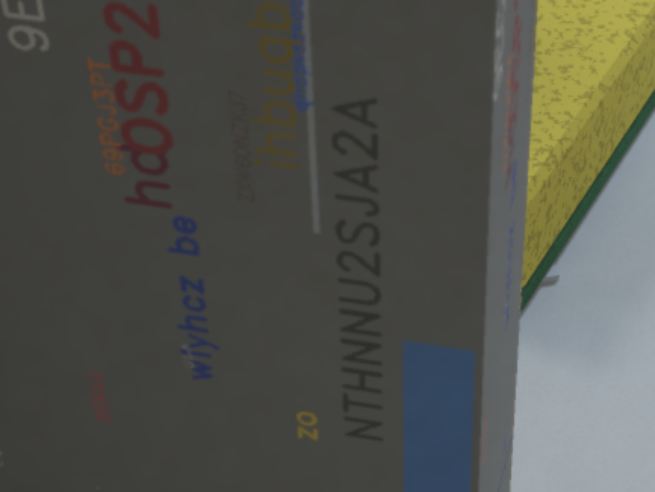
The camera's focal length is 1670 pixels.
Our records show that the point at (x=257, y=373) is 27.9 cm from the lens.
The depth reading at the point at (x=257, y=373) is 27.9 cm.
